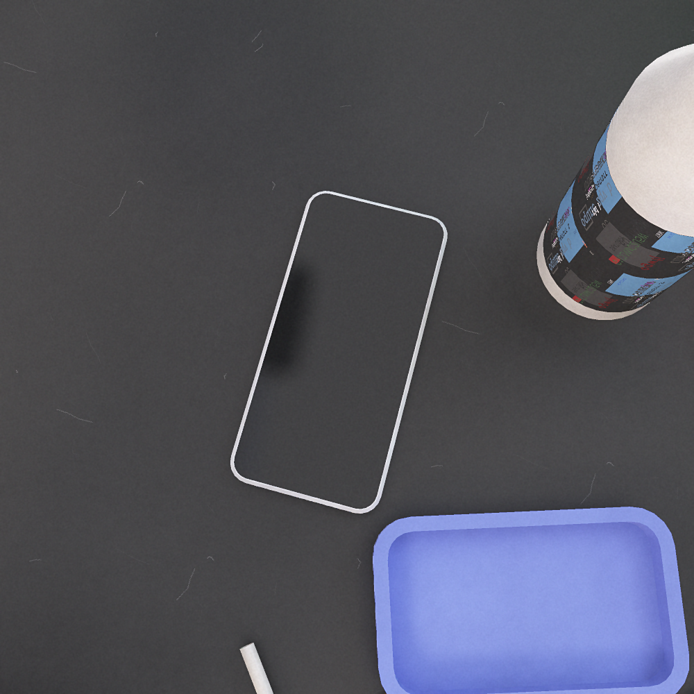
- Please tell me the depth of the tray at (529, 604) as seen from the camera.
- 36.9 centimetres.
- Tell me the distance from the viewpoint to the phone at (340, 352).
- 39.3 centimetres.
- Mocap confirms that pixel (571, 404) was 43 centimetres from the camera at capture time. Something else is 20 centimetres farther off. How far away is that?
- 63 centimetres.
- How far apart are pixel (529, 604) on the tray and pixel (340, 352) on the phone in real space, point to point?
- 16 centimetres.
